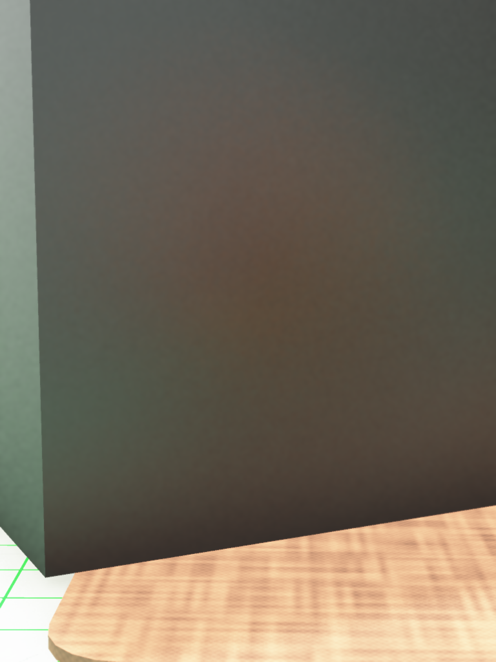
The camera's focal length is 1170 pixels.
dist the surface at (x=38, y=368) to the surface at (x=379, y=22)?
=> 9.8 centimetres
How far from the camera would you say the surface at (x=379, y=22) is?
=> 23.8 centimetres
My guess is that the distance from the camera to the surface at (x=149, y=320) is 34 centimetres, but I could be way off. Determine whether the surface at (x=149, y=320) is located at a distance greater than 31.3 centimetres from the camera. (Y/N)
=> N
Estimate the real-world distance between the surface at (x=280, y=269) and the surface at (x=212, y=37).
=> 4.7 centimetres
